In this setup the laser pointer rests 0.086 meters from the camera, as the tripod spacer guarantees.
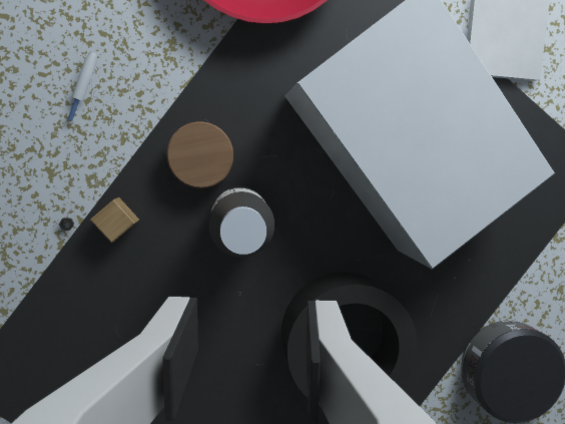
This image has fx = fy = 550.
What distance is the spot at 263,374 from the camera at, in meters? 0.484 meters.
